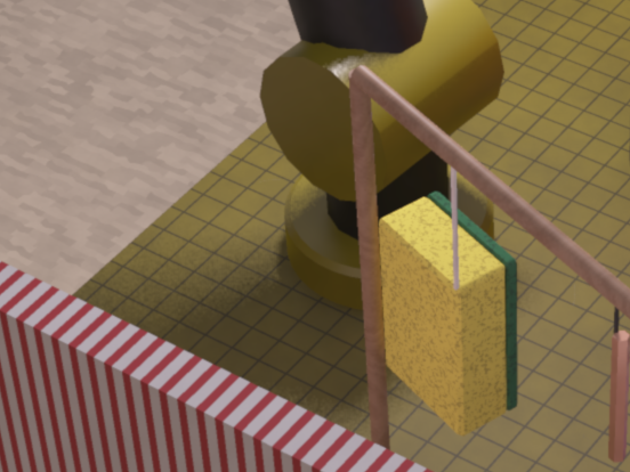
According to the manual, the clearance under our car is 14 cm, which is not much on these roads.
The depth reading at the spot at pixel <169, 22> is 278.3 cm.
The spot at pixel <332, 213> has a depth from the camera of 152.3 cm.
